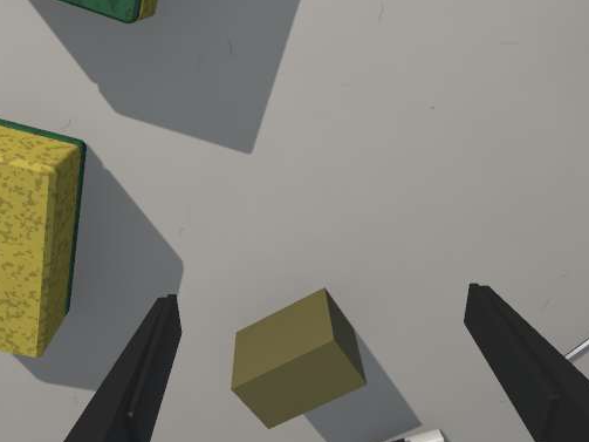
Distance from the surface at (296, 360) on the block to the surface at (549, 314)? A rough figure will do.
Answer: 15 centimetres
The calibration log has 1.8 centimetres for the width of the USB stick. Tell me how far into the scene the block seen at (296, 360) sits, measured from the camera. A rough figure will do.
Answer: 21 centimetres
